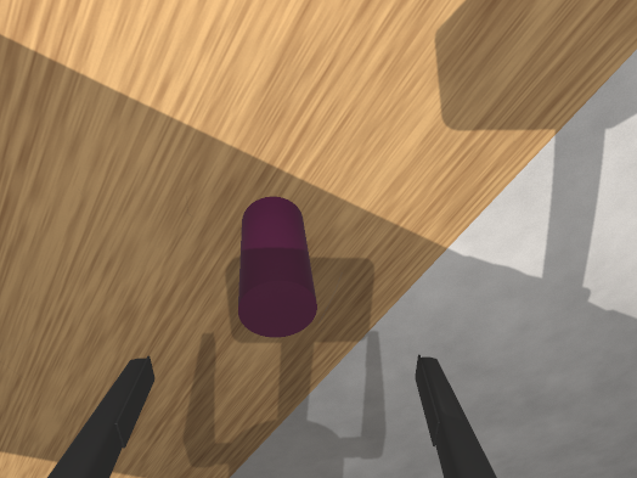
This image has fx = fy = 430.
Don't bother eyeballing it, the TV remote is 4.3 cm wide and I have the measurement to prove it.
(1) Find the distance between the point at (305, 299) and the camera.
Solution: The camera sees the point at (305, 299) at a depth of 16.4 cm.
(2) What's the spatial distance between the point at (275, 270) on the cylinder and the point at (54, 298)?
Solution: In the real scene, the point at (275, 270) on the cylinder and the point at (54, 298) are separated by 13.9 cm, point to point.
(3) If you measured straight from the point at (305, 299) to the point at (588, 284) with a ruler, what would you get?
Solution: The segment joining the point at (305, 299) and the point at (588, 284) has a length of 20.2 cm.
